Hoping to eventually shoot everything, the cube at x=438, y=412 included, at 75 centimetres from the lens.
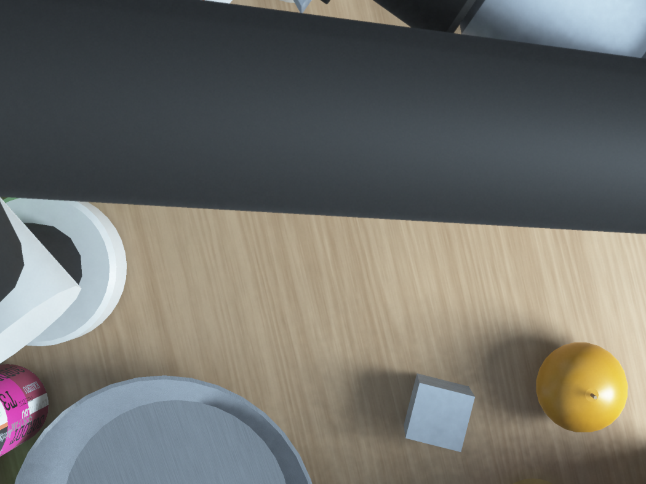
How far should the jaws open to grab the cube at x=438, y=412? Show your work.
Distance ≈ 64.4 cm
Endpoints: (409, 405), (468, 420)
Size in the image = √((468 − 409)² + (420 − 405)²) = 61 px
Focal length ≈ 840 px
Physical size = distance × size in the image / focal length = 64.4 × 61 / 840 = 4.7 cm
